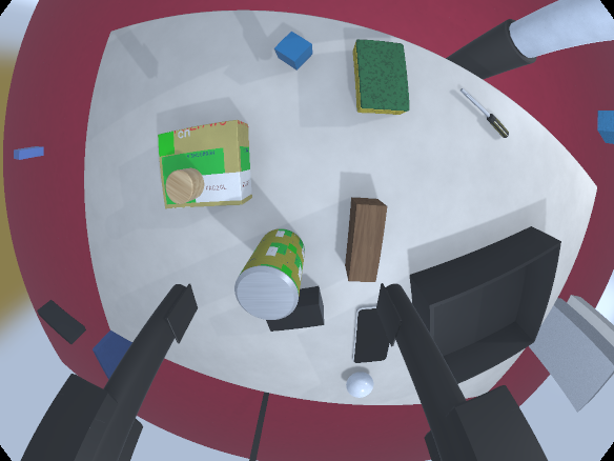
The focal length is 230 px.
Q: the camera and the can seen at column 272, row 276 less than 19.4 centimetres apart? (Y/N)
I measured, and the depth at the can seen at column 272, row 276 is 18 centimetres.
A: Y
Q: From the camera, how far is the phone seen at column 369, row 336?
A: about 31.7 centimetres
